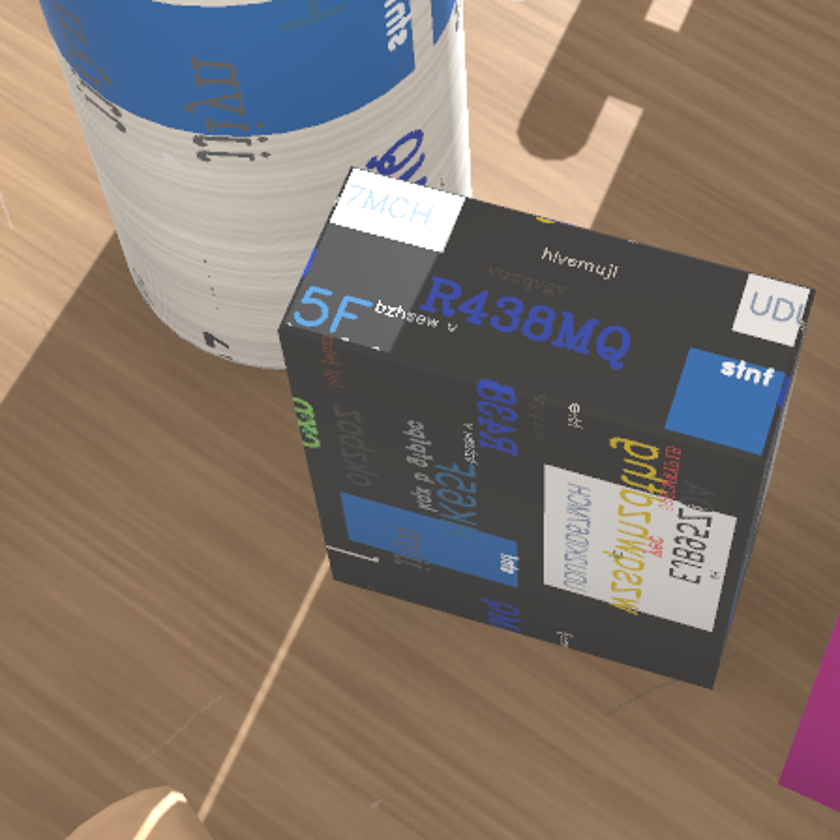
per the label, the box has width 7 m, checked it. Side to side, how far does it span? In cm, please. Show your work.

7 m can't be right, so I'll go by the picture.
Depth: about 26.2 cm
Endpoints: (285, 362), (765, 489)
Apparent size = sqrt((765 - 285)^2 + (489 - 362)^2) = 497 px
Focal length: about 1900 px
Physical size = depth * apparent size / focal length = 26.2 * 497 / 1900 = 6.9 cm
